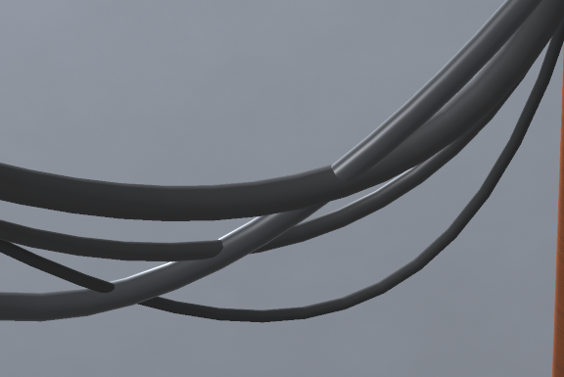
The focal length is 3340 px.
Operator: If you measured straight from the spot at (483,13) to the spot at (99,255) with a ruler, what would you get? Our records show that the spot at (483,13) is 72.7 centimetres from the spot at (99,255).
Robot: 72.7 centimetres
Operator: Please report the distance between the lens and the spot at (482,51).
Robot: About 83.4 centimetres
